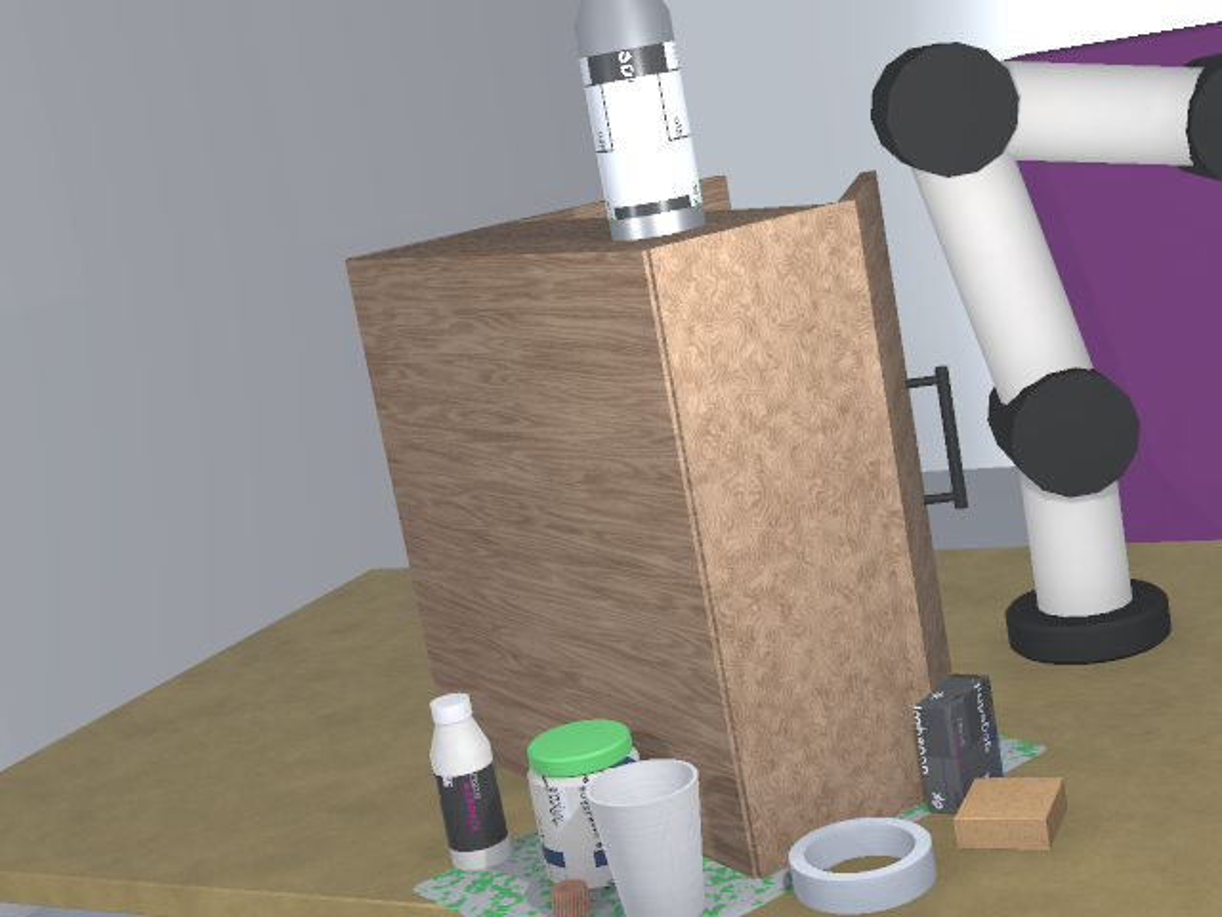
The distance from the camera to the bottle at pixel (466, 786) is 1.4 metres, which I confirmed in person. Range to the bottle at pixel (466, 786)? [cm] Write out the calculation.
Distance from the camera = 140.0 cm (your figure)
No estimate is needed, so the answer is 140.0 cm.
